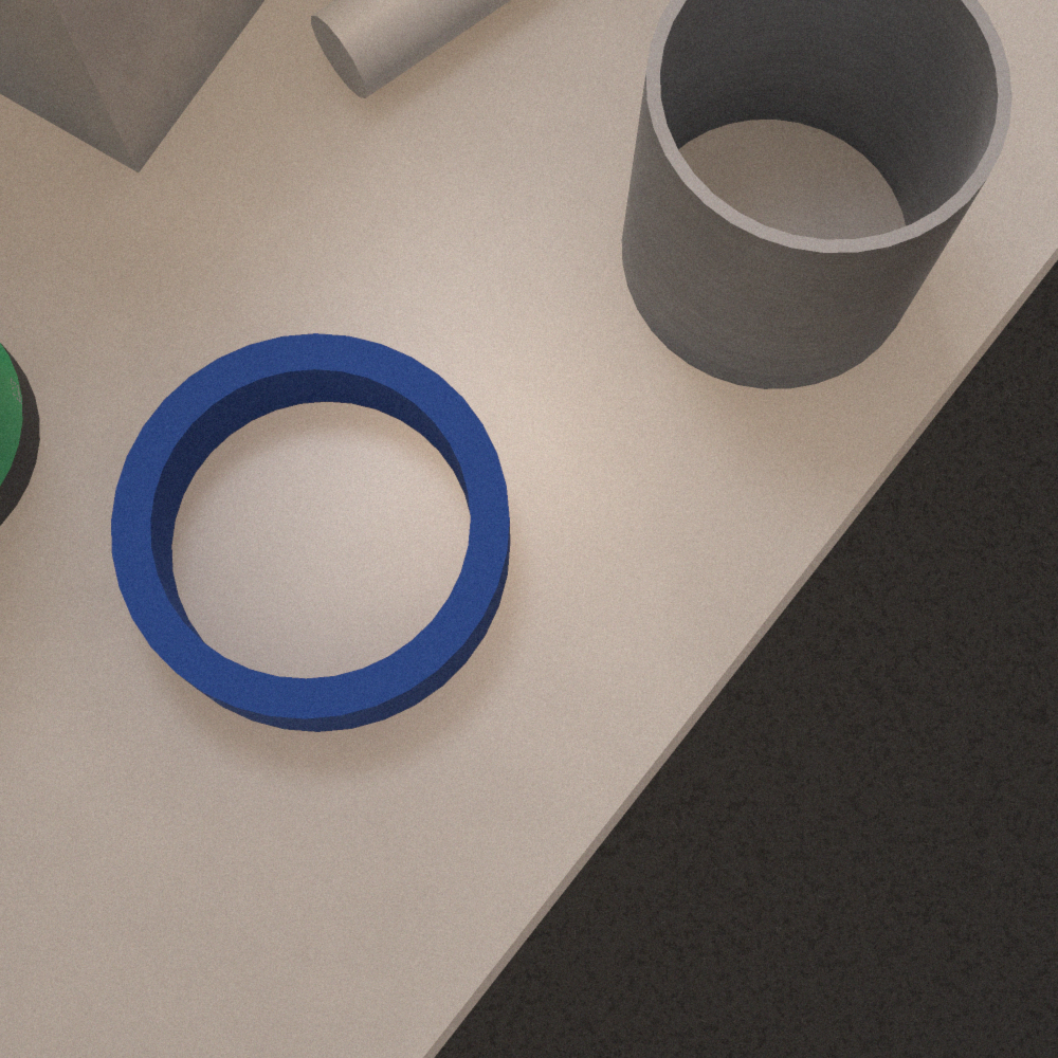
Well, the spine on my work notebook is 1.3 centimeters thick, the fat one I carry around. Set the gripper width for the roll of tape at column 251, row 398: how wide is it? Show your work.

Distance from the camera ≈ 37.5 cm
Endpoints: (111, 532), (509, 532)
Apparent span = 509 - 111 = 398 px
Focal length ≈ 1580 px
Physical span = distance from the camera * apparent span / focal length = 37.5 * 398 / 1580 = 9.4 cm
